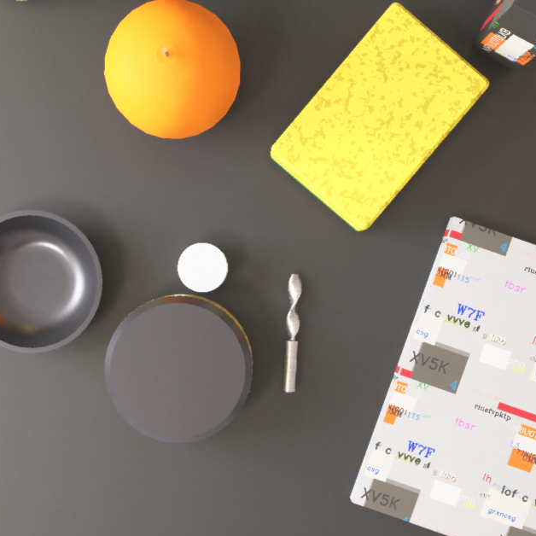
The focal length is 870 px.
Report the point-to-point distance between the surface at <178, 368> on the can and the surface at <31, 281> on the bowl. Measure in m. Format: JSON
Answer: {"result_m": 0.108}
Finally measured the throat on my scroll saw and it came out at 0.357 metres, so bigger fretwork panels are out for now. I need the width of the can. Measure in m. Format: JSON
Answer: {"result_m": 0.084}
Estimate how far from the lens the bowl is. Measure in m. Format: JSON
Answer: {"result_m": 0.524}
